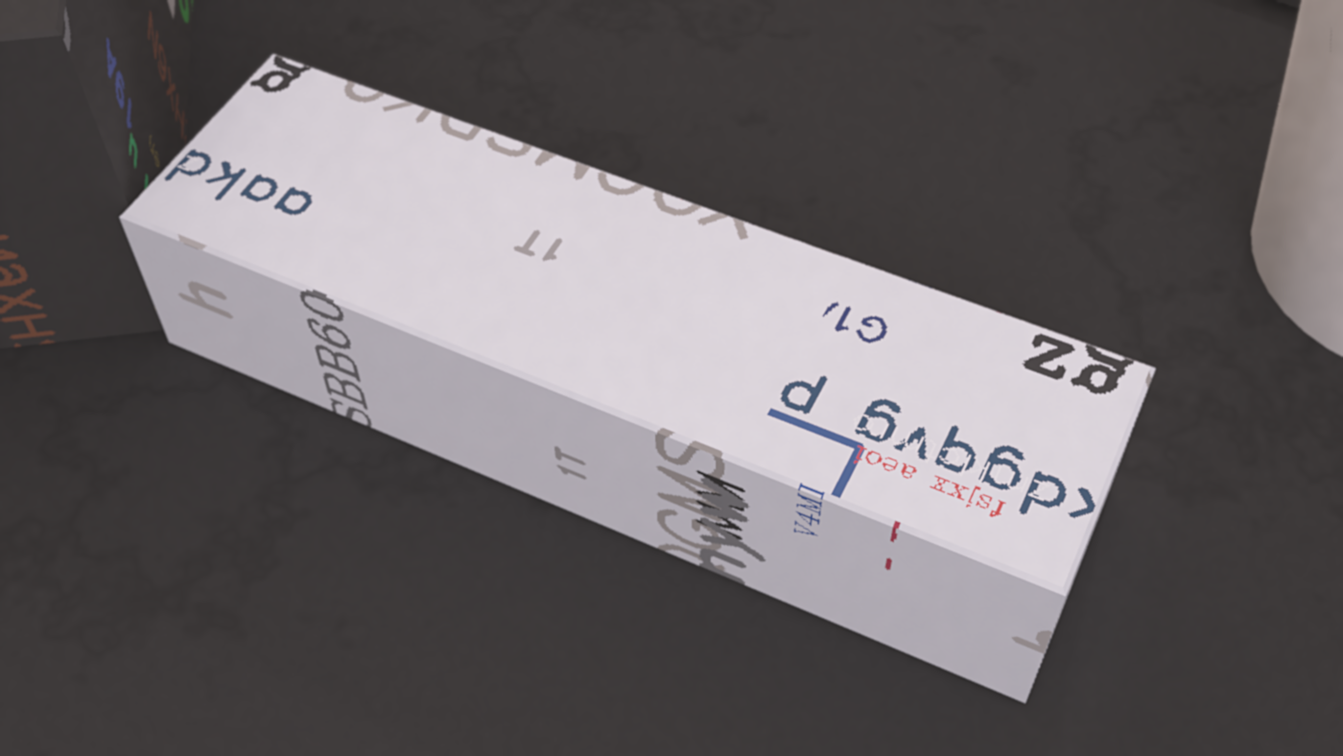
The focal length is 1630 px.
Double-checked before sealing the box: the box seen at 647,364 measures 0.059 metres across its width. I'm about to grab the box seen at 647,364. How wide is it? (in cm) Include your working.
Actual size ≈ 5.9 cm (from the question)
There's nothing to calculate: the width is 5.9 cm.
